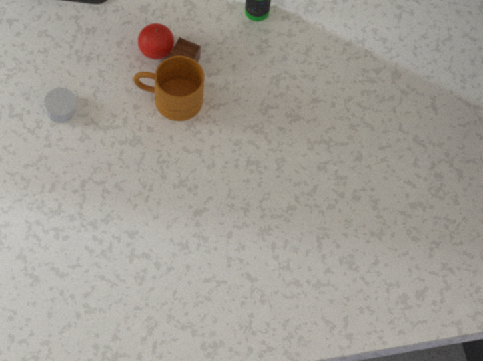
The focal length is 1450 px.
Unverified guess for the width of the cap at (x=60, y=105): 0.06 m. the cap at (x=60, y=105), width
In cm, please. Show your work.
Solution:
Distance from the camera ≈ 236.8 cm
Edge pixels: (45, 107), (76, 102)
Size in pixels = √((76 - 45)² + (107 - 102)²) = 31 px
Physical size = distance from the camera × size in pixels / focal length = 236.8 × 31 / 1450 = 5.1 cm
